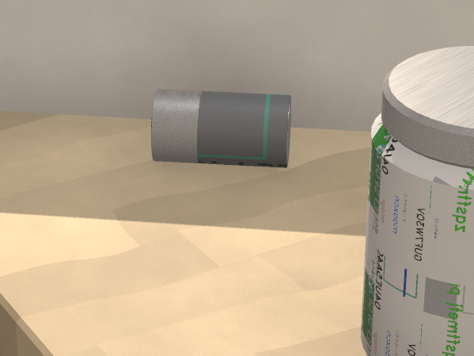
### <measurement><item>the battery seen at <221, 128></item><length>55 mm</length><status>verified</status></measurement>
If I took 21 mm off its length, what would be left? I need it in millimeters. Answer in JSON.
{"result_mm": 34}

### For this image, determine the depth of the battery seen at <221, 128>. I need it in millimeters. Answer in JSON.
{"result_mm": 698}

